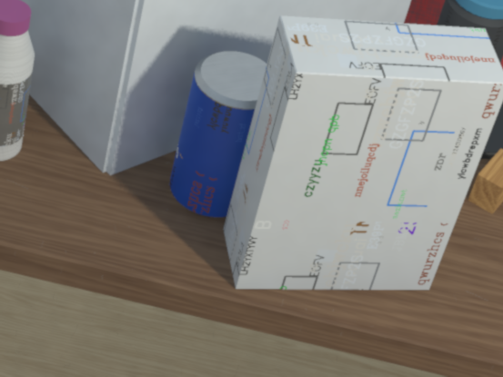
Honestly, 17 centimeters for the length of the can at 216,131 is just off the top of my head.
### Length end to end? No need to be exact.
13 centimeters

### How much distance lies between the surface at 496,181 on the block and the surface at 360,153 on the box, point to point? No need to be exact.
22 centimeters

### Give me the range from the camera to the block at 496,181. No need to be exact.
130 centimeters

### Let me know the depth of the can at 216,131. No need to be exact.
117 centimeters

